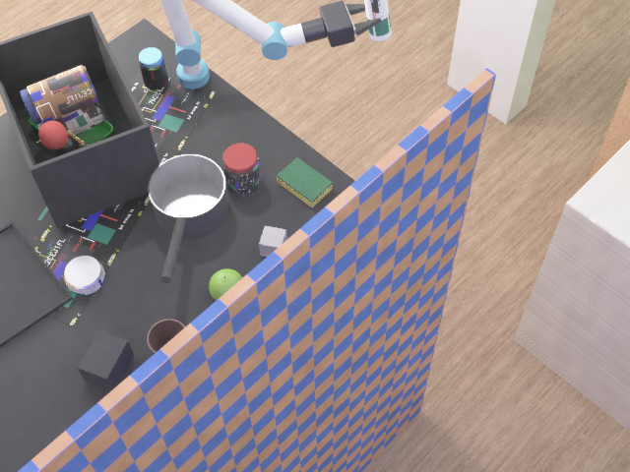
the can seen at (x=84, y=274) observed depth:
1.97 meters
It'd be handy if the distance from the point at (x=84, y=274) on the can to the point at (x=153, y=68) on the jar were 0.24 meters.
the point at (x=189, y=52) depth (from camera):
2.19 meters
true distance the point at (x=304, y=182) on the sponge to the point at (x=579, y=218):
0.71 meters
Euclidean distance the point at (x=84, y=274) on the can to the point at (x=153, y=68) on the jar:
0.56 meters
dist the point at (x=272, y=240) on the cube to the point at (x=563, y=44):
2.08 meters
